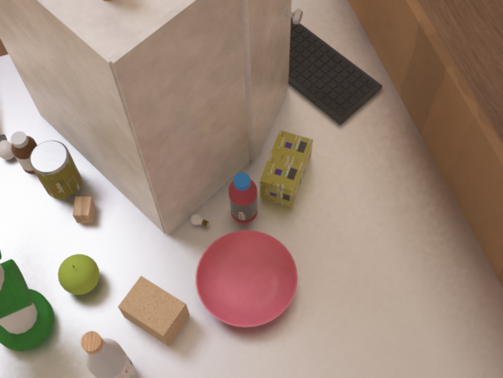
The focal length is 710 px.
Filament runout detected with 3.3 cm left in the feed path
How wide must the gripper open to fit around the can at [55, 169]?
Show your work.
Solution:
Depth ≈ 132.8 cm
Opposite edges: (38, 178), (73, 161)
Apparent size = sqrt((73 - 38)^2 + (178 - 161)^2) = 39 px
Actual size = depth * apparent size / focal length = 132.8 * 39 / 710 = 7.3 cm
